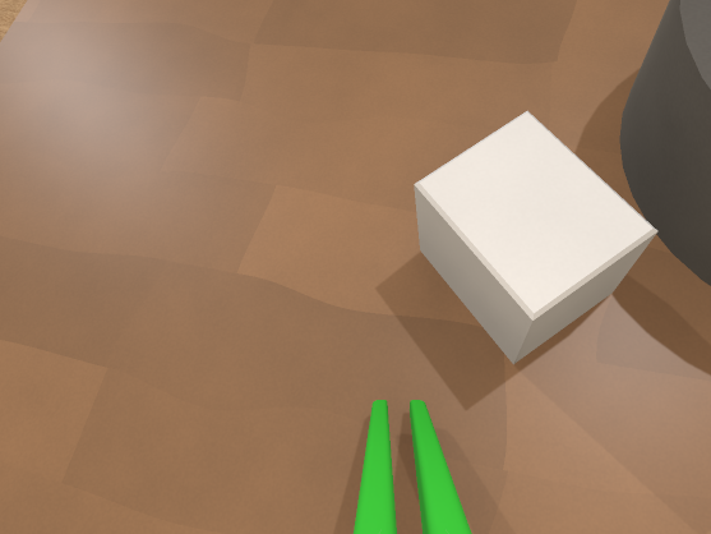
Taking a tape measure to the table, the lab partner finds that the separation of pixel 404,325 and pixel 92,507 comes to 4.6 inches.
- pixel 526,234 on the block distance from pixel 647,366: 2.6 inches
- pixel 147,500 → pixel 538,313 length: 5.3 inches
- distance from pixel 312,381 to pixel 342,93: 4.8 inches
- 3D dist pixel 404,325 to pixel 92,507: 4.6 inches
